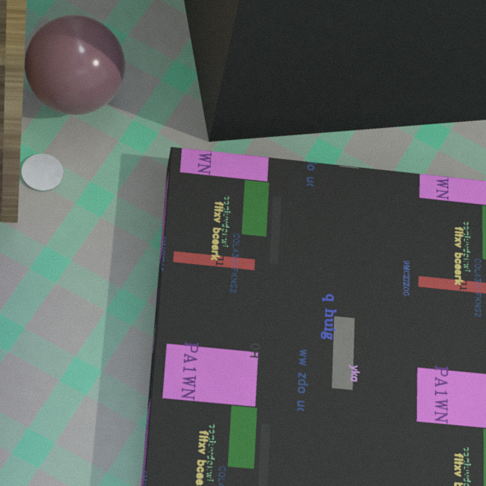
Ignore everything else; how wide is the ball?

I'd say 5.5 centimetres.

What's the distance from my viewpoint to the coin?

I'd say 108.7 centimetres.

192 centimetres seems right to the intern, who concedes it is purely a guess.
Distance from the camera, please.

About 108.7 centimetres.

